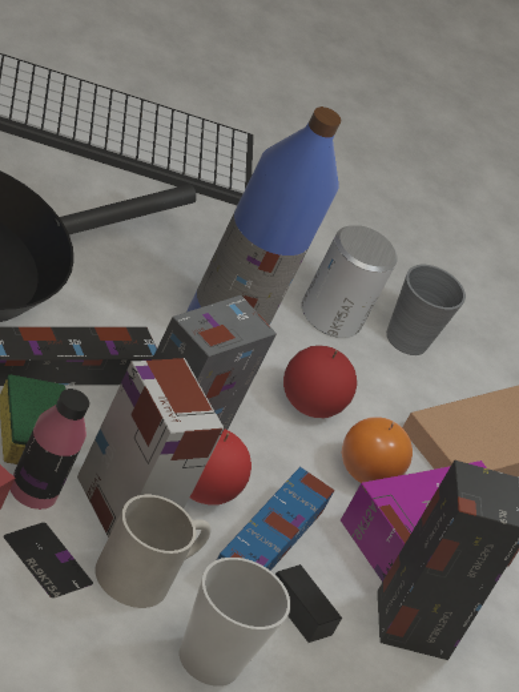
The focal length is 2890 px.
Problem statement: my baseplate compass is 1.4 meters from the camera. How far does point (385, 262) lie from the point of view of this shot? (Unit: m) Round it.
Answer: 3.2
